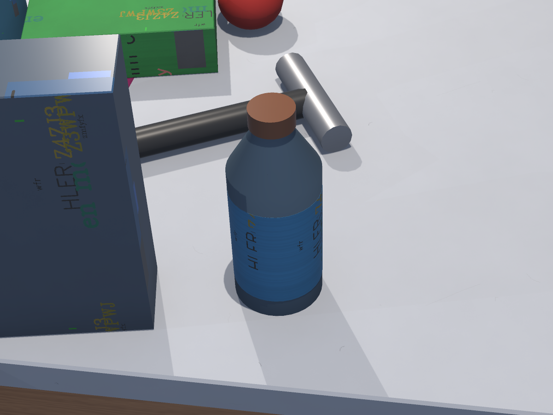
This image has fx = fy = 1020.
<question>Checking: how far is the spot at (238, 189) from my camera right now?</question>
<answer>Approx. 63.4 cm</answer>
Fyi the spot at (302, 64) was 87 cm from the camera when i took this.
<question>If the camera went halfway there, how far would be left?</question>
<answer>43.5 cm</answer>
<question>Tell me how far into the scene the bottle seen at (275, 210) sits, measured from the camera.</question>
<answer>Approx. 63 cm</answer>
